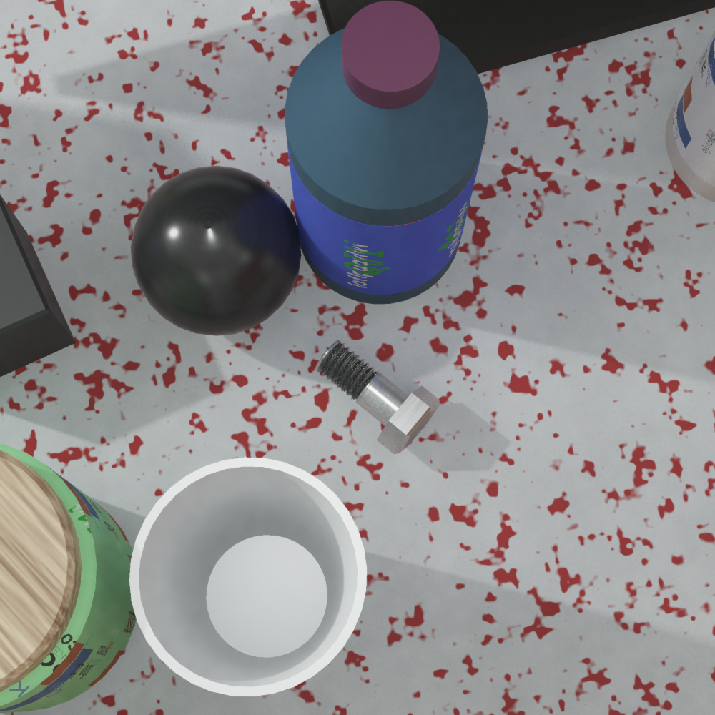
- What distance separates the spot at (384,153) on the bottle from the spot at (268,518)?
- 15.5 centimetres
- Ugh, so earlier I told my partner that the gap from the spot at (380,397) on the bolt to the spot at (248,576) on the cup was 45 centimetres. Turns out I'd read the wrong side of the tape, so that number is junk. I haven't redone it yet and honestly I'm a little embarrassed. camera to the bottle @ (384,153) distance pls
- 46.2 centimetres
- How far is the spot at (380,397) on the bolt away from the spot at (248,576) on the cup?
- 8.8 centimetres
